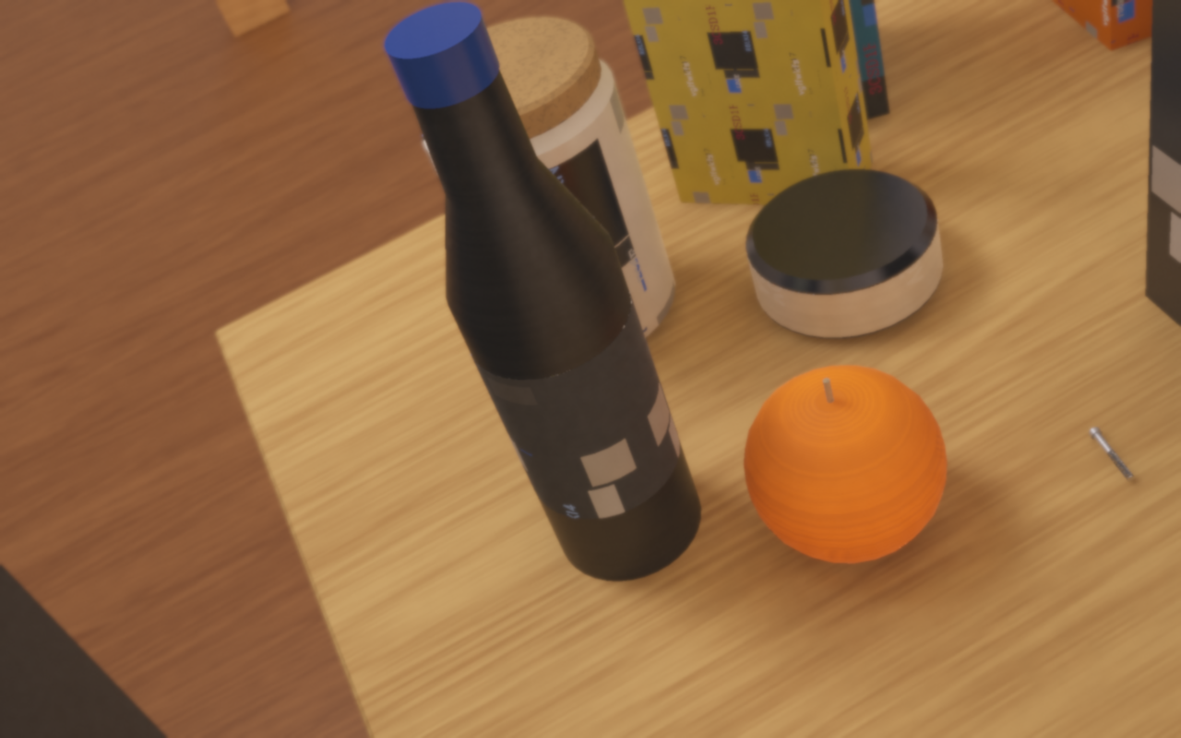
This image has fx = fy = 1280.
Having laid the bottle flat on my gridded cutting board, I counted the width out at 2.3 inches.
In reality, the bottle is 2.3 inches wide.
